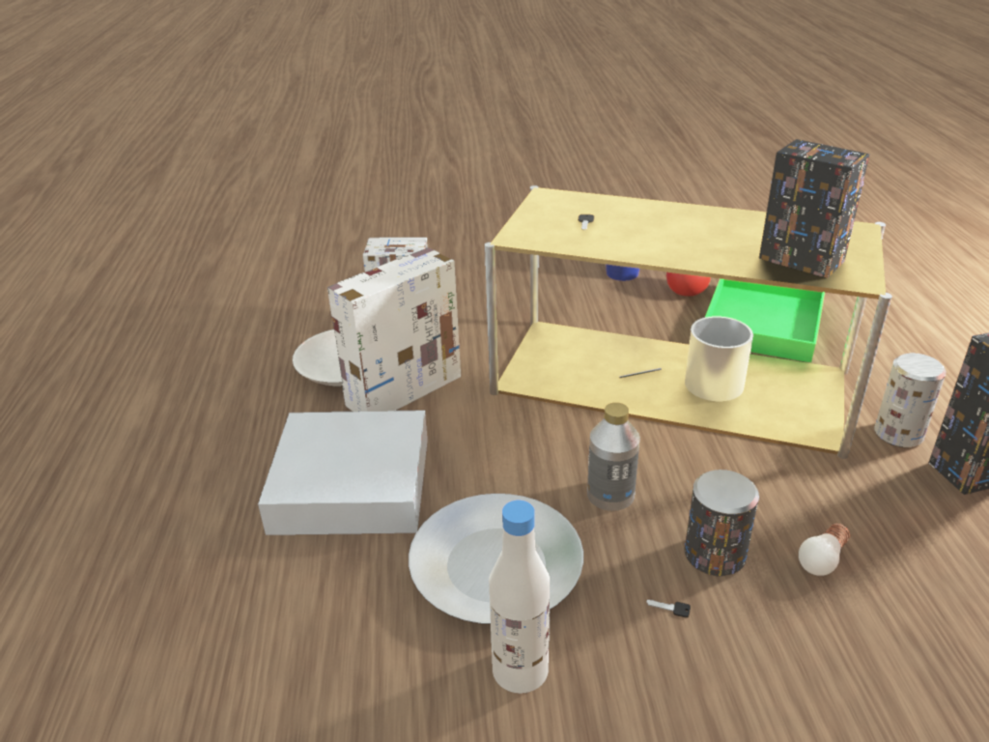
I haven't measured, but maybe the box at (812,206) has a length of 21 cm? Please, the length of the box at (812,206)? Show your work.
Depth: about 106.9 cm
Opposite edges: (796, 268), (824, 145)
Size in pixels = sqrt((824 - 796)^2 + (268 - 145)^2) = 126 px
Focal length: about 840 px
Actual size = depth * size in pixels / focal length = 106.9 * 126 / 840 = 16.0 cm
